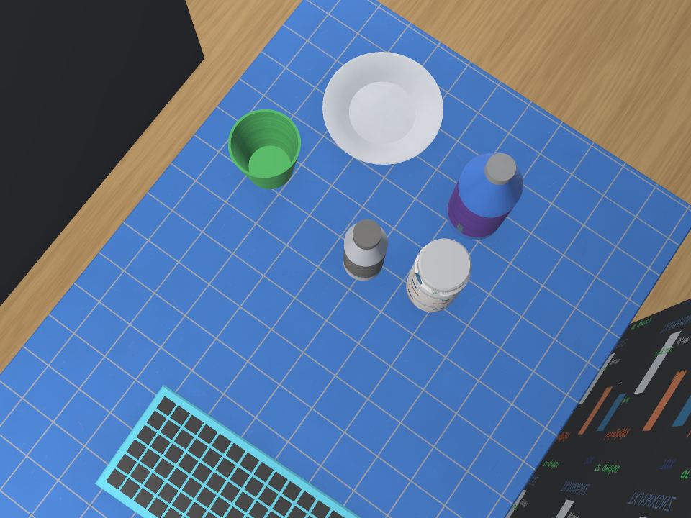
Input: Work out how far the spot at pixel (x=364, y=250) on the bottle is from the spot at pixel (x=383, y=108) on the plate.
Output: 23.9 cm
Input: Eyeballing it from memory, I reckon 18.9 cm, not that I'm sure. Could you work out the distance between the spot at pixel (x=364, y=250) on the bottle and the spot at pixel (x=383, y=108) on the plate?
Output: 23.9 cm
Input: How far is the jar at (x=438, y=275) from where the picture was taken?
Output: 85.4 cm
